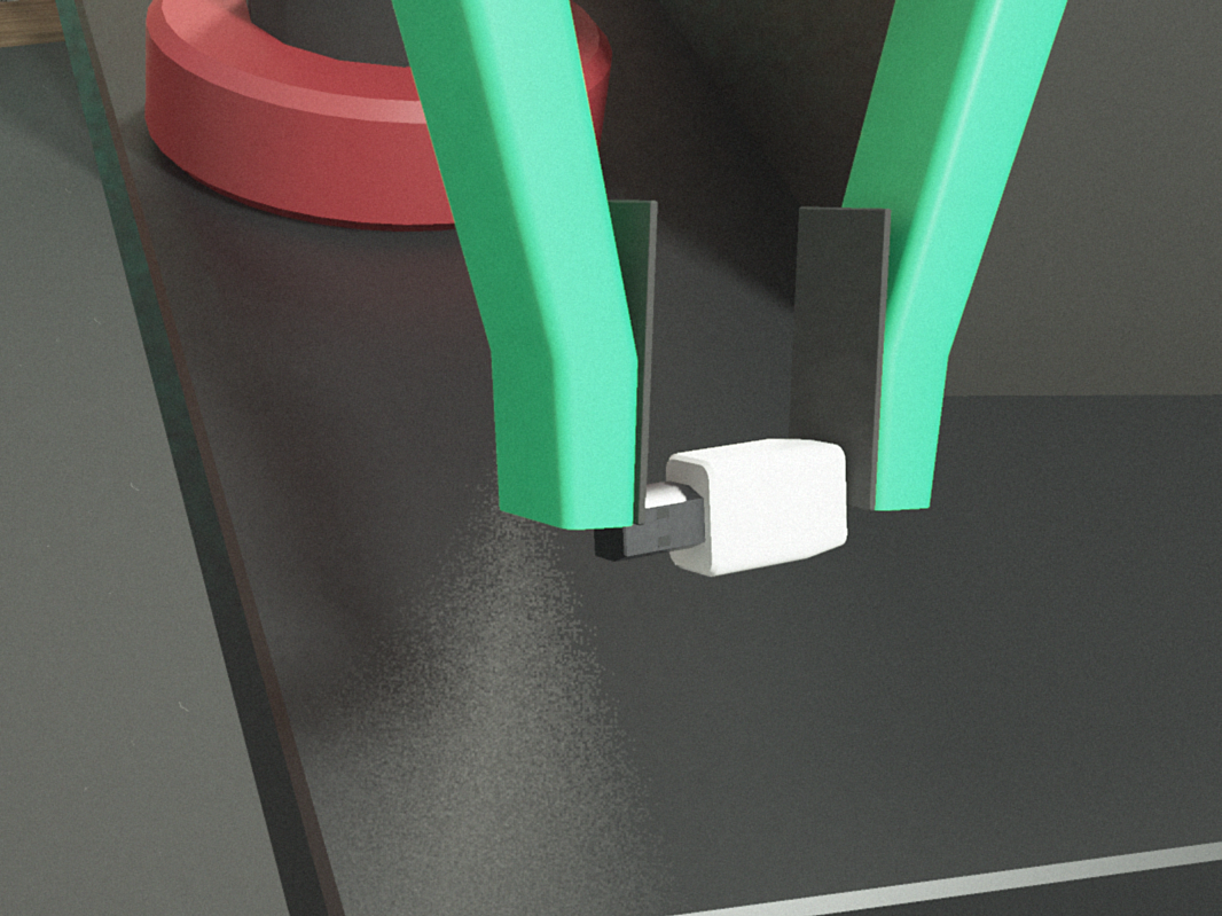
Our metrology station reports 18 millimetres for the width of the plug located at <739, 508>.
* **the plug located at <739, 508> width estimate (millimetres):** 18
